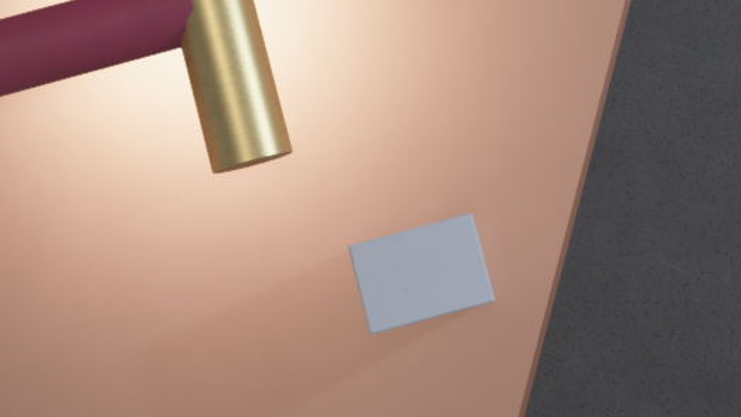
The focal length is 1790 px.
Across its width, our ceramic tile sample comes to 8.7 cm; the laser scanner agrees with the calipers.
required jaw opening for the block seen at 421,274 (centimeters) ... 2.7
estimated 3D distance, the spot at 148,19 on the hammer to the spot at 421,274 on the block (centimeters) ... 12.1
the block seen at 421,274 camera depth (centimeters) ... 54.7
